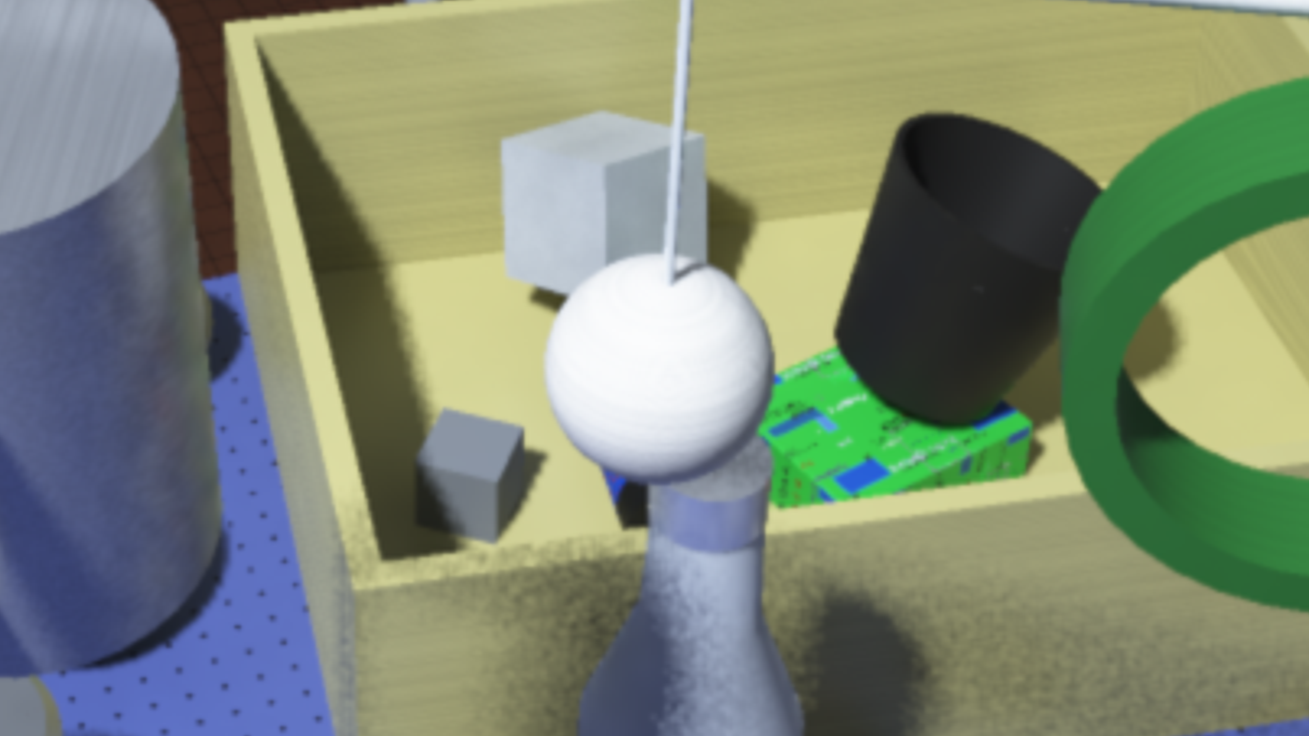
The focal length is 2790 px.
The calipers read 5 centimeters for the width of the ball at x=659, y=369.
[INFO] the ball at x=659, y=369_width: 5 centimeters.
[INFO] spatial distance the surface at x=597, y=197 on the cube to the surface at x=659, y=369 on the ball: 72 centimeters.
